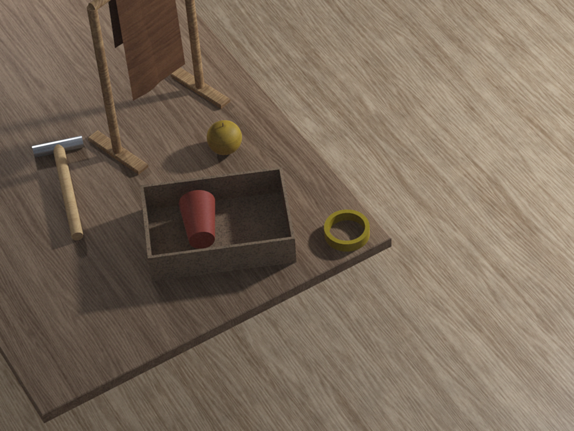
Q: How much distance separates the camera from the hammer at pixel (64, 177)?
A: Roughly 11.9 ft from the viewpoint.
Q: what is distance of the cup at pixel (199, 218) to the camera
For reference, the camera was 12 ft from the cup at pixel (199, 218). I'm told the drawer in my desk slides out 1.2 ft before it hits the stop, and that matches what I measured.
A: The answer is 12 ft.
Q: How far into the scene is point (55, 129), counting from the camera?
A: 13 ft.
